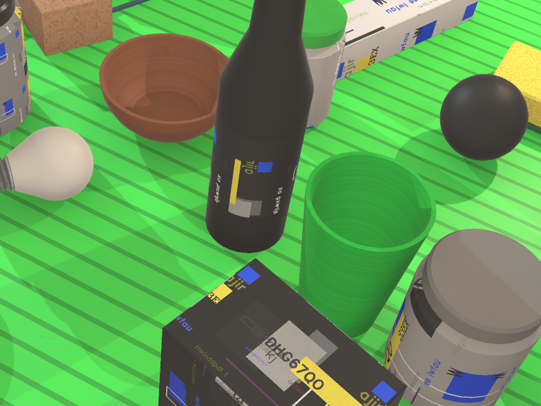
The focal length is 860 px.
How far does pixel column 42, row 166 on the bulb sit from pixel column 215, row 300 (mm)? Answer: 248
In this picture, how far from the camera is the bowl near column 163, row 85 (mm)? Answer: 723
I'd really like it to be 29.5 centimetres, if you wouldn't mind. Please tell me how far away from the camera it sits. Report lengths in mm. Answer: 723
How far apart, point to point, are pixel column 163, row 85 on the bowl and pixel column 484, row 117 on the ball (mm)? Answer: 265
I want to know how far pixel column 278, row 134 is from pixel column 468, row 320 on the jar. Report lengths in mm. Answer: 163
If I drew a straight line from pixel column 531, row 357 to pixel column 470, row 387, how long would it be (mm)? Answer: 99
